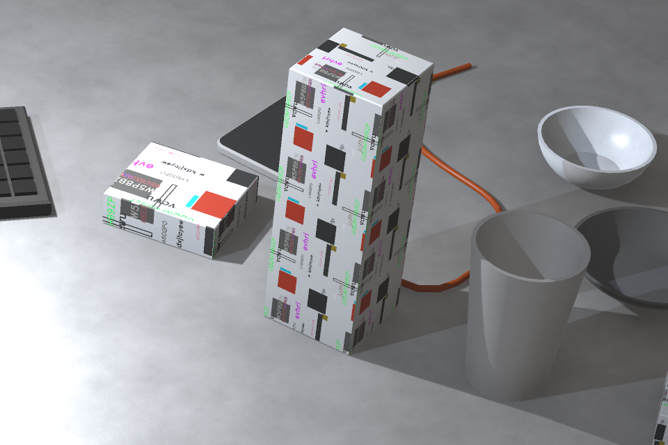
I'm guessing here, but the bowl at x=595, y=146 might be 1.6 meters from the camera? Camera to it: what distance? about 1.68 meters
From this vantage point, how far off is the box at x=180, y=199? about 1.53 meters
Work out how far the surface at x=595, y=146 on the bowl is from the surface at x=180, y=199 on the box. about 0.36 meters
